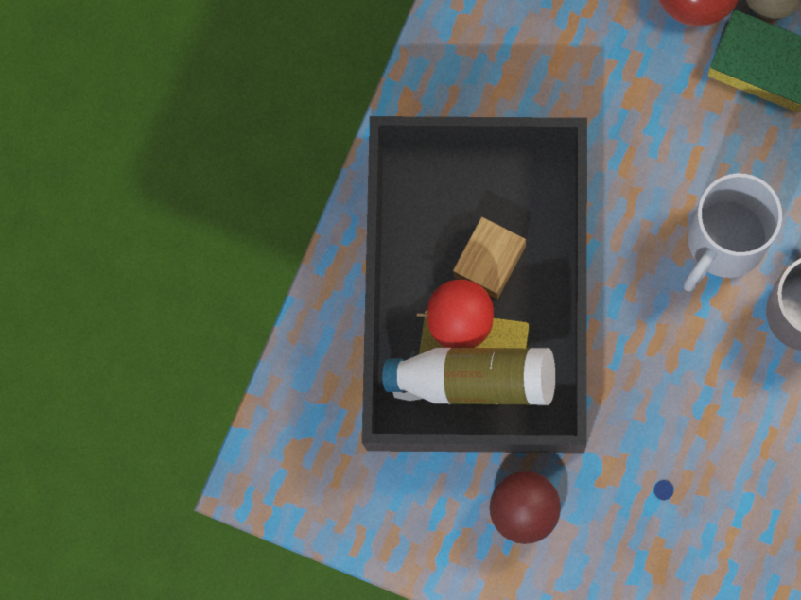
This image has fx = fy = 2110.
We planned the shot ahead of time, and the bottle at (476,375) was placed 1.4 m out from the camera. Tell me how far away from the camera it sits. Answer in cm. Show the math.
Depth ≈ 140.0 cm (from the question)
So the depth is 140.0 cm.
